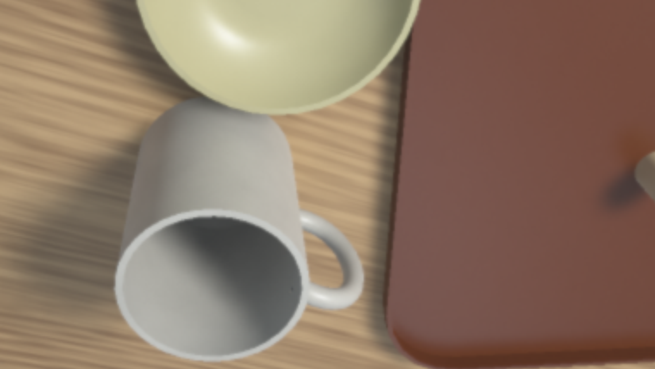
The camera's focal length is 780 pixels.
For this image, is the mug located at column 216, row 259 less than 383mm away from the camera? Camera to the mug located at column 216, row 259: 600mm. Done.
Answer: no
